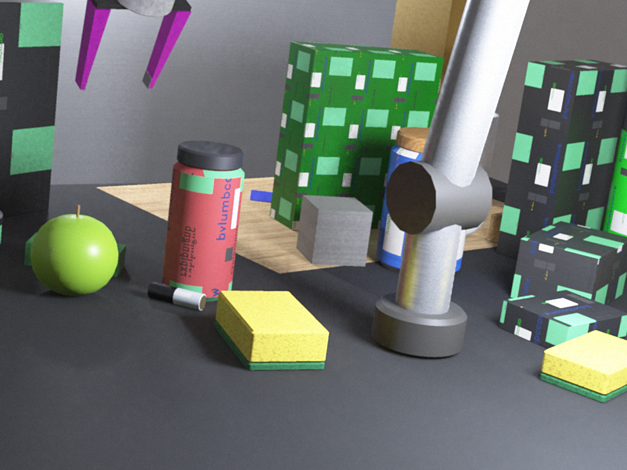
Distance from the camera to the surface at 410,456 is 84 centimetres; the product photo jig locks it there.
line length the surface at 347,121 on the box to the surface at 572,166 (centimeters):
25
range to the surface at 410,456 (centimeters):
84
